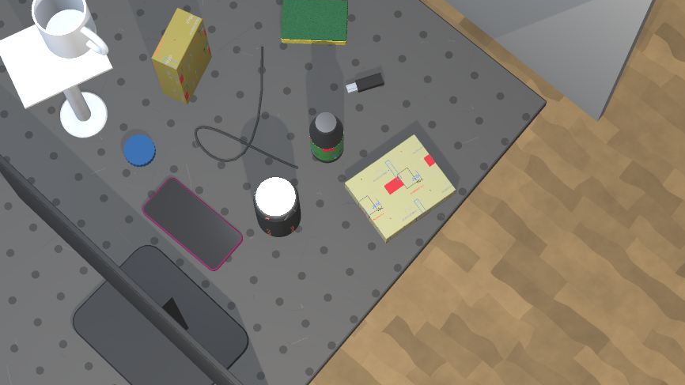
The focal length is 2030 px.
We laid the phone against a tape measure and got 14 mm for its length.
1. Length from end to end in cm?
I think there's been a mix-up: it looks like 14 cm, not 14 mm.
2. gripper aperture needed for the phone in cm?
About 7 cm
